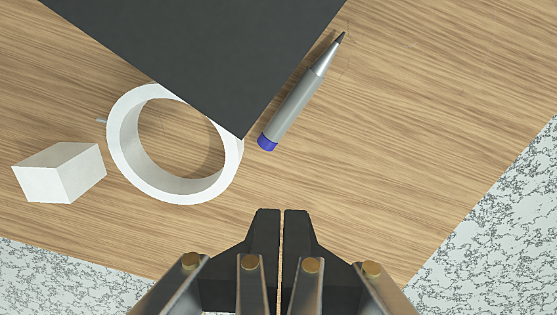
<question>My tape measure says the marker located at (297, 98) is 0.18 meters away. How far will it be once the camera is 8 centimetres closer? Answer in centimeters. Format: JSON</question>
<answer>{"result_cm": 10}</answer>
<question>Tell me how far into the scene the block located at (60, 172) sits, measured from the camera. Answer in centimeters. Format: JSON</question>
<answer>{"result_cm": 18.8}</answer>
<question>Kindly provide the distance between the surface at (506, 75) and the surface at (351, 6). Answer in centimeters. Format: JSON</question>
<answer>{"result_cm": 11.4}</answer>
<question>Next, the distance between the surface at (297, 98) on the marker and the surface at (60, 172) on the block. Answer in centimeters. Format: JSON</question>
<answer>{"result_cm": 17.3}</answer>
